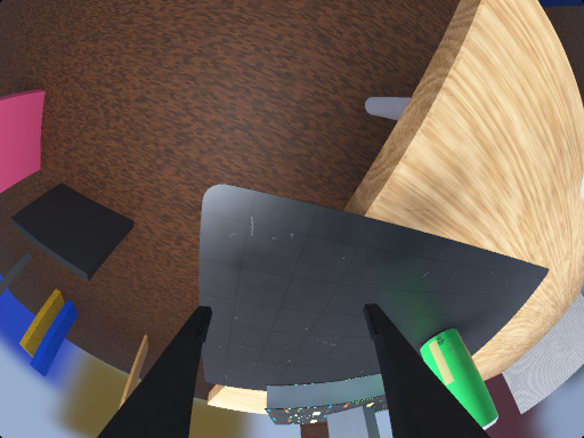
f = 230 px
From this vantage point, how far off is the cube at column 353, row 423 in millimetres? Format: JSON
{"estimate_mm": 211}

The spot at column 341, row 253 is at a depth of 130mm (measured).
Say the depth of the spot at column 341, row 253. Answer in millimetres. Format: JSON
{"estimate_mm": 130}

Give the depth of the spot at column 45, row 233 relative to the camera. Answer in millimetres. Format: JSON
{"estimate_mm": 669}

